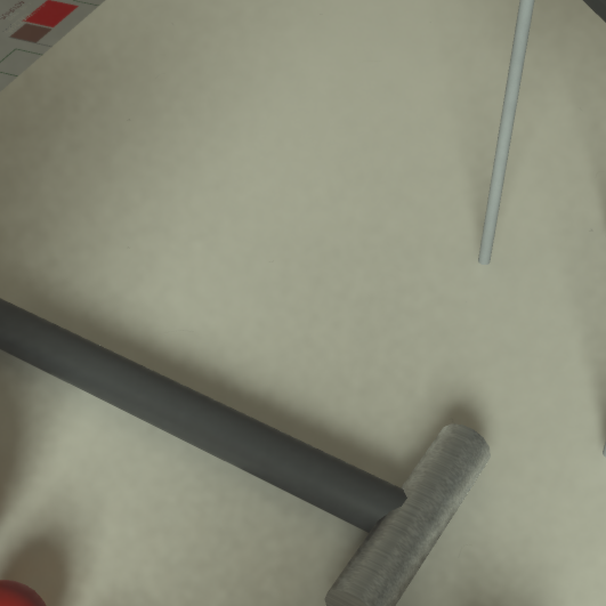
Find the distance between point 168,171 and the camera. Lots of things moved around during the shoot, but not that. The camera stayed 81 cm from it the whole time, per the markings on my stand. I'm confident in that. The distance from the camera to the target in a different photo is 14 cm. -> 81 cm.
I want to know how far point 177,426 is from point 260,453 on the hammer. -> 5.2 cm.
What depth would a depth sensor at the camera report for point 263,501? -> 58.5 cm.
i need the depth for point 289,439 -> 58.1 cm.
